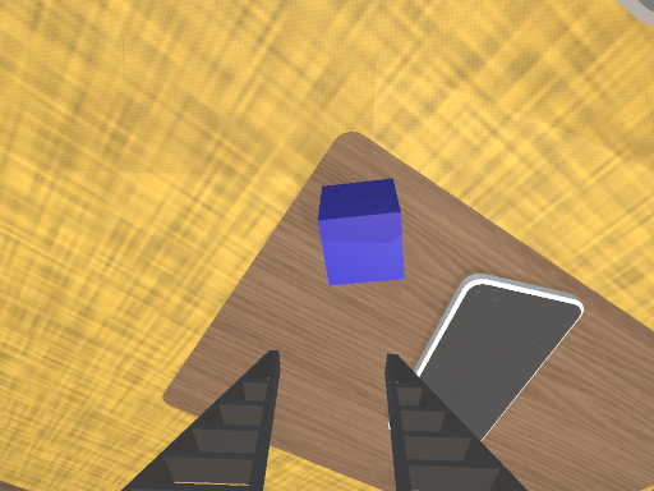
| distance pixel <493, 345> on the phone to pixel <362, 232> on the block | 12.3 cm. |
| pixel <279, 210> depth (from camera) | 19.9 cm. |
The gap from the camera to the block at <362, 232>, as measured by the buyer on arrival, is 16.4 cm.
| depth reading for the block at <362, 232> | 16.4 cm. |
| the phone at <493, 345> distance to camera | 23 cm. |
